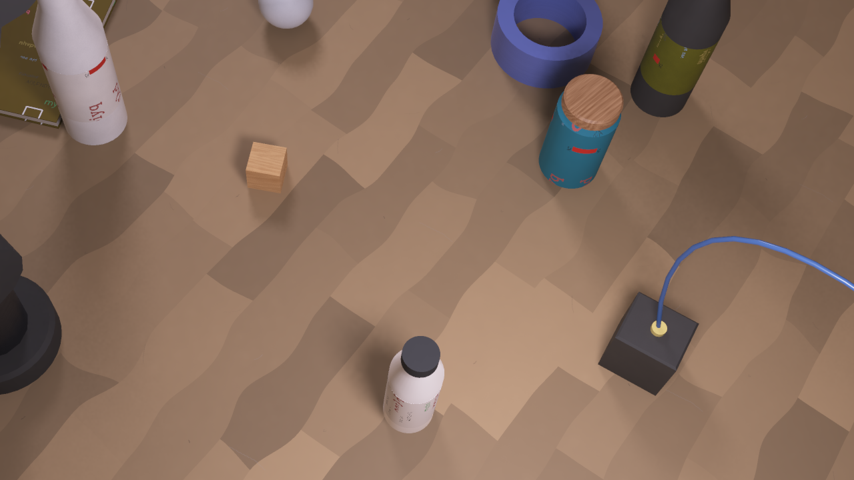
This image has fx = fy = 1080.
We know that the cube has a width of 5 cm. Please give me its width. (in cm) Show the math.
Physical size = 5.0 cm (your figure)
There's nothing to calculate: the width is 5.0 cm.
